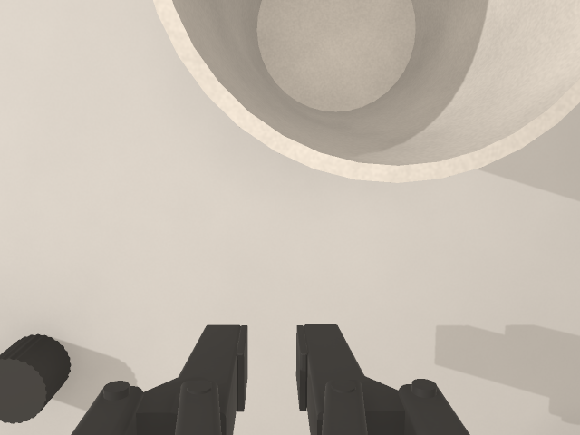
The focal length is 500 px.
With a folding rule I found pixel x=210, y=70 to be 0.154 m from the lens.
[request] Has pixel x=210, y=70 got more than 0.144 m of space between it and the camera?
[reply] Yes
